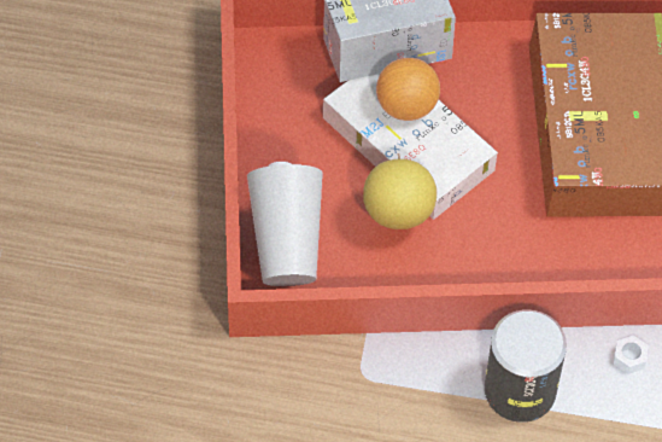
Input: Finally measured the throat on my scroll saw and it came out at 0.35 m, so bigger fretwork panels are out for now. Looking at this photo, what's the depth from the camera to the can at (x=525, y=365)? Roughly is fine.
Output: roughly 2.4 m
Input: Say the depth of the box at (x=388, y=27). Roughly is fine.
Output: roughly 2.6 m
